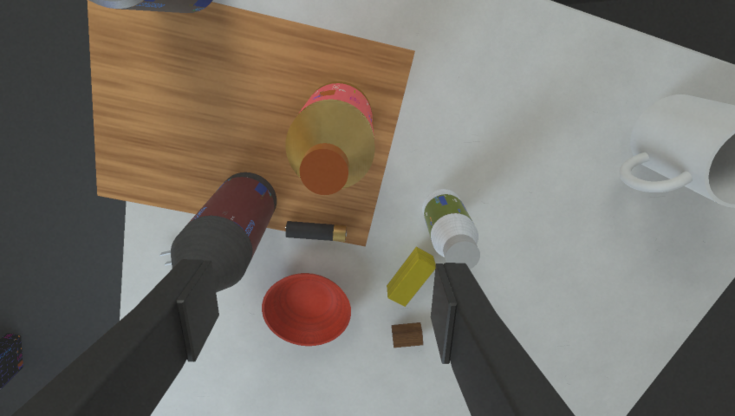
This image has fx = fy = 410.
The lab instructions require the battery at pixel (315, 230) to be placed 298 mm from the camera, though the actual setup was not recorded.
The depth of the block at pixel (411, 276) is 455 mm.
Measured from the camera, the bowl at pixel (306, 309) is 500 mm away.
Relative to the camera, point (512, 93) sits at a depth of 399 mm.
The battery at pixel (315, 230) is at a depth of 441 mm.
